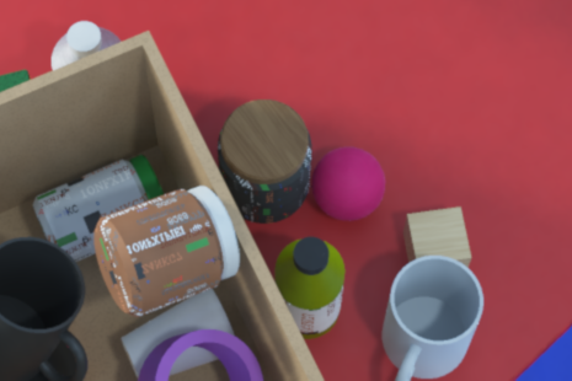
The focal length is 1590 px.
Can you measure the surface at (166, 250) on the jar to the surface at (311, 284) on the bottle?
0.16 m
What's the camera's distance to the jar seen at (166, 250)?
1.25 m
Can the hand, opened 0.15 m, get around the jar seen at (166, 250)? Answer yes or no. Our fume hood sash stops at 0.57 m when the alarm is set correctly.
yes
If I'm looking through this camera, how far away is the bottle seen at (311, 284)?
1.35 m
